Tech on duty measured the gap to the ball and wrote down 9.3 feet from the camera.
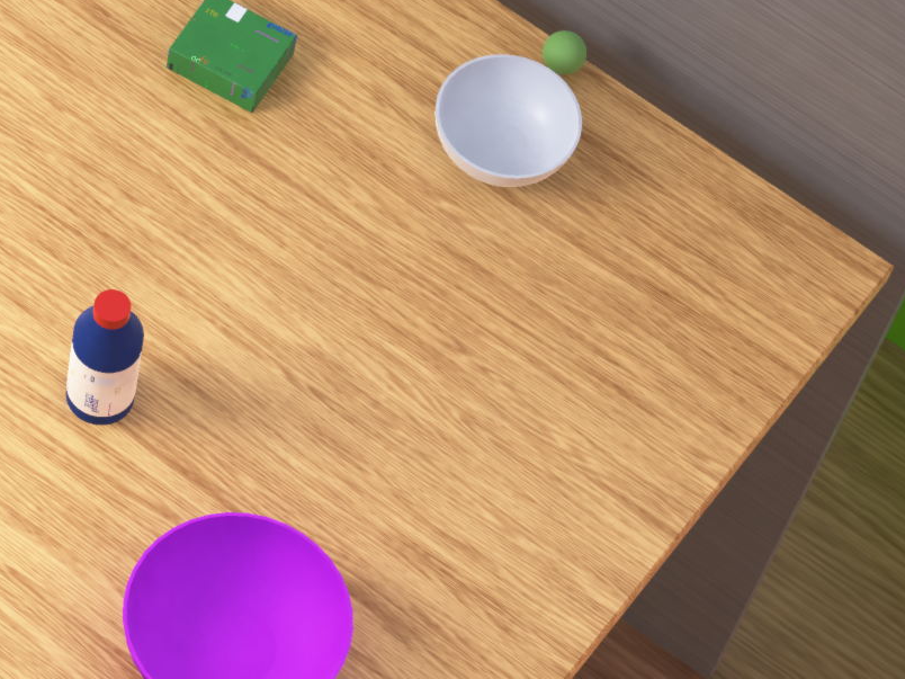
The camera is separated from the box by 9.2 feet.
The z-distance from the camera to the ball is 9.3 feet.
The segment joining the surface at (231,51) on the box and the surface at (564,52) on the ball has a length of 0.9 feet.
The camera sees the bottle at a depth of 8.4 feet.
